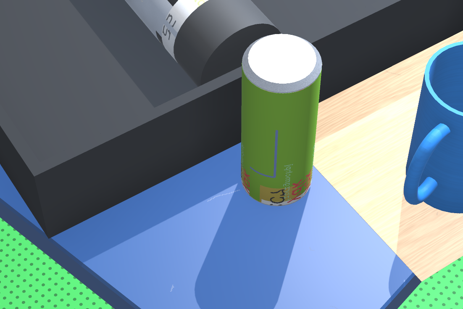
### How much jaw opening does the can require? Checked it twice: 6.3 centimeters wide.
6.3 centimeters.

